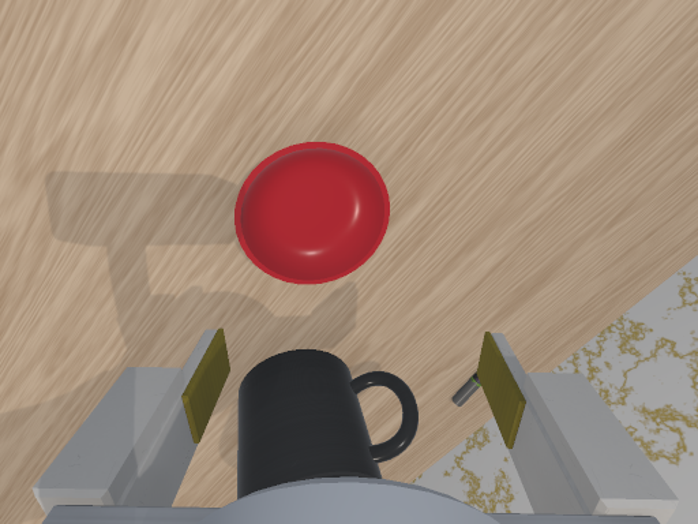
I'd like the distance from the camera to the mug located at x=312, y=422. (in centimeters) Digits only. 21.4
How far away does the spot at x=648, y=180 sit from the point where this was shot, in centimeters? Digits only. 25.3
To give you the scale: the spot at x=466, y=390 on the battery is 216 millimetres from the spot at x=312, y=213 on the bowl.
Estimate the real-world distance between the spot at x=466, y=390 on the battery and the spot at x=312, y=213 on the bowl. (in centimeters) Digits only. 21.6
